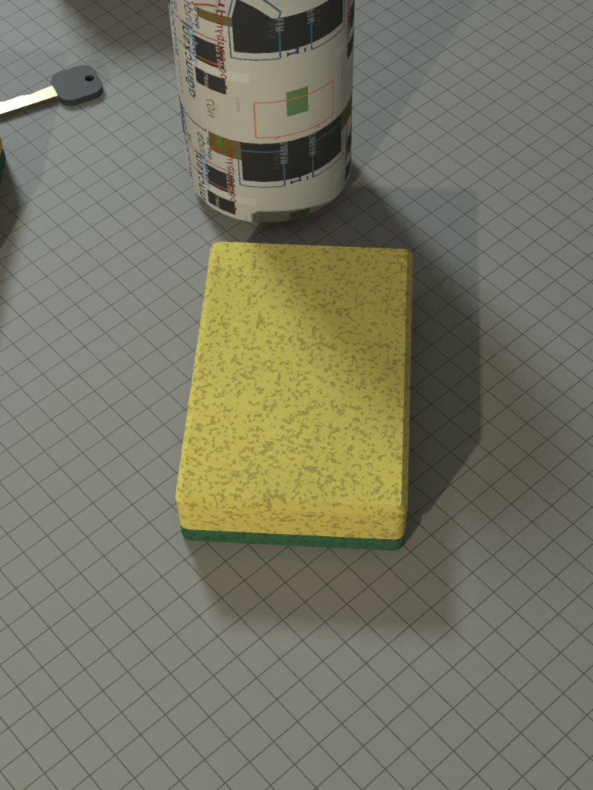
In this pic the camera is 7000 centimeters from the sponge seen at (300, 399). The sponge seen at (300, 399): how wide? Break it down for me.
7000 centimeters can't be right, so I'll go by the picture.
Distance ≈ 41.7 cm
Opposite edges: (190, 390), (409, 400)
Span in pixels = √((409 - 190)² + (400 - 390)²) = 219 px
Focal length ≈ 1310 px
Physical span = distance · span in pixels / focal length = 41.7 · 219 / 1310 = 7.0 cm
